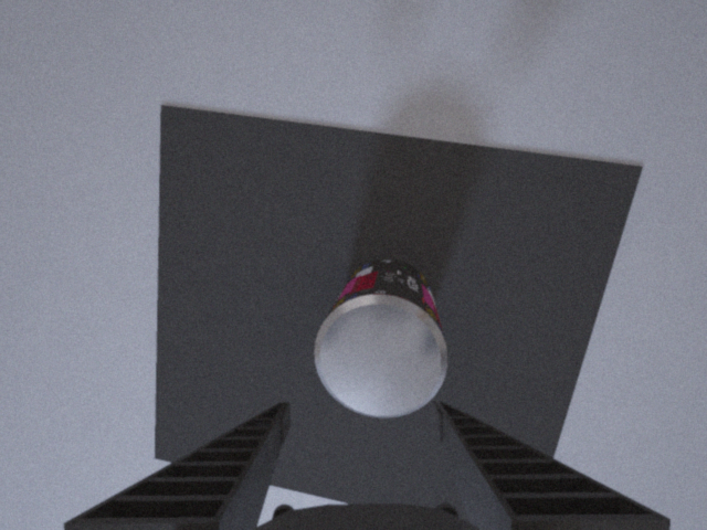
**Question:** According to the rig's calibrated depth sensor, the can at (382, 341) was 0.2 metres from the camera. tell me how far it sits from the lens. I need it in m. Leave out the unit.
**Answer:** 0.2

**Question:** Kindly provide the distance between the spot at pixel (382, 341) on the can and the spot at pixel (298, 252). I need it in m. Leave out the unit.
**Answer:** 0.14

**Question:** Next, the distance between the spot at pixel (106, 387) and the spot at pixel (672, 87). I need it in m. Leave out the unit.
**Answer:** 0.551

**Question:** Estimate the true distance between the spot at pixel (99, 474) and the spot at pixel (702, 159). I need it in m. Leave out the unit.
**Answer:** 0.625

